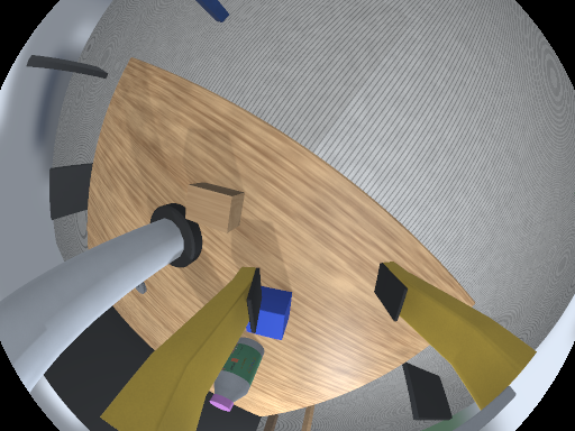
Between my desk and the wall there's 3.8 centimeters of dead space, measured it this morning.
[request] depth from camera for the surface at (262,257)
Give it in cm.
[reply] 22.5 centimeters or so.
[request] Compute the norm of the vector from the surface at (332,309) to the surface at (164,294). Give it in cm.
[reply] 29.5 centimeters
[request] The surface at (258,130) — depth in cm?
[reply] 19.2 centimeters or so.
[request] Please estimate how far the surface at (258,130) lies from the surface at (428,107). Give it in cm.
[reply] About 94.8 centimeters apart.
